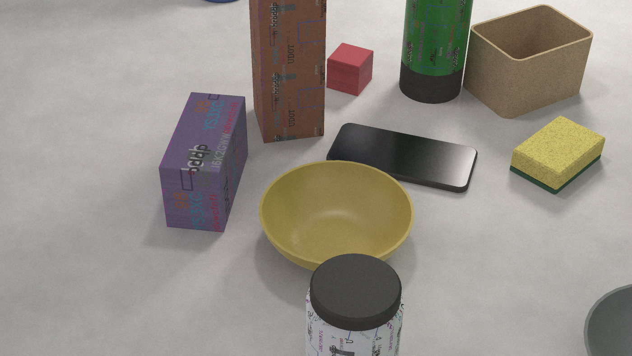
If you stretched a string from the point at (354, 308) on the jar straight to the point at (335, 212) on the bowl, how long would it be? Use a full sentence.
The segment joining the point at (354, 308) on the jar and the point at (335, 212) on the bowl has a length of 9.4 inches.

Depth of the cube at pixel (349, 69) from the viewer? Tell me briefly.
The depth of the cube at pixel (349, 69) is 40.1 inches.

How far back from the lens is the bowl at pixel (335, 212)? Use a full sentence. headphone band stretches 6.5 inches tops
The camera is separated from the bowl at pixel (335, 212) by 34.3 inches.

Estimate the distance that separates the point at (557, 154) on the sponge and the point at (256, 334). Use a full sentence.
Going straight from the point at (557, 154) on the sponge to the point at (256, 334) covers 15 inches.

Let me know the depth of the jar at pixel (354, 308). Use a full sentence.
The jar at pixel (354, 308) has a depth from the camera of 25.2 inches.

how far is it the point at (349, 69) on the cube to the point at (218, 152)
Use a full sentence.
The 3D distance between the point at (349, 69) on the cube and the point at (218, 152) comes to 10.2 inches.

